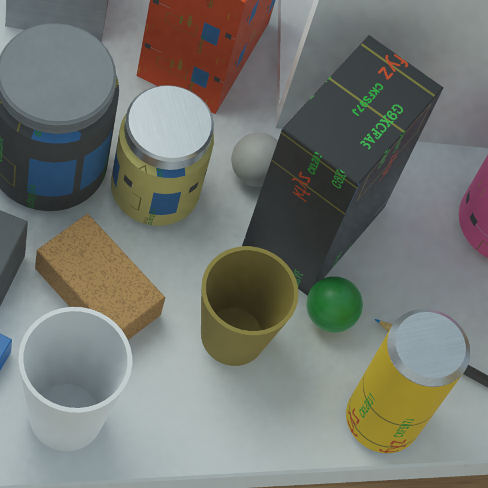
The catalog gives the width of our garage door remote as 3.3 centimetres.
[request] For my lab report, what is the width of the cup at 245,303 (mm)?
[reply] 64 mm
